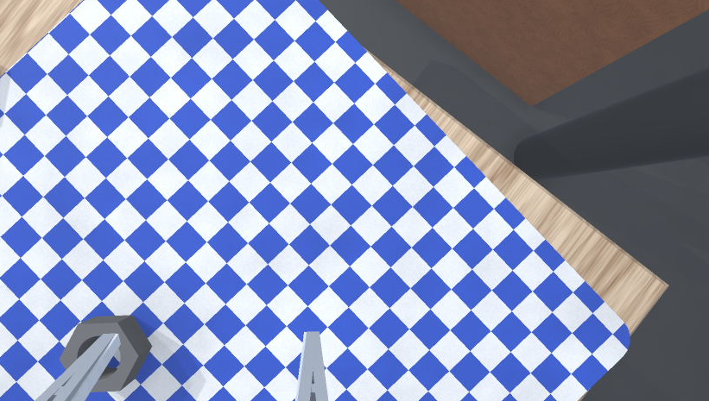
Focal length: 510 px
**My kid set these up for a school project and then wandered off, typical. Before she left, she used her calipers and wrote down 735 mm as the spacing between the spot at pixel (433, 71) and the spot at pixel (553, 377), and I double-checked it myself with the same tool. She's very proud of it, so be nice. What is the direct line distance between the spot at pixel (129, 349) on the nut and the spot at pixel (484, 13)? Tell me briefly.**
673 mm

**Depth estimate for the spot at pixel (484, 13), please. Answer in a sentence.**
The depth is 724 mm.

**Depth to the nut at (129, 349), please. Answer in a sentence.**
The camera is 209 mm from the nut at (129, 349).

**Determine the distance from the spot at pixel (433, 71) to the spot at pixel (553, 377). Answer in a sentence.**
That's given as 735 mm.

